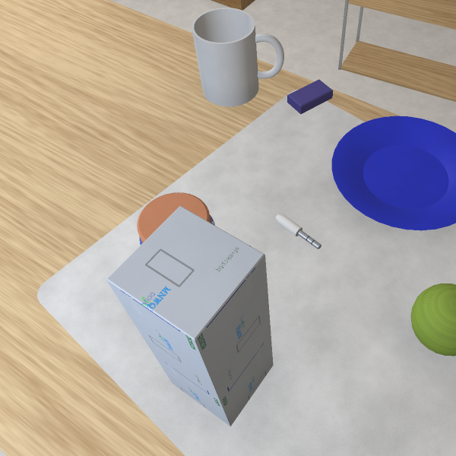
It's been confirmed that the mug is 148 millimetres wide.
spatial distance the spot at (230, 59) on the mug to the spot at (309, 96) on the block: 155 millimetres.
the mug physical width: 148 millimetres.
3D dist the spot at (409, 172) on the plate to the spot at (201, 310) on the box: 518 millimetres.
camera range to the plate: 773 millimetres.
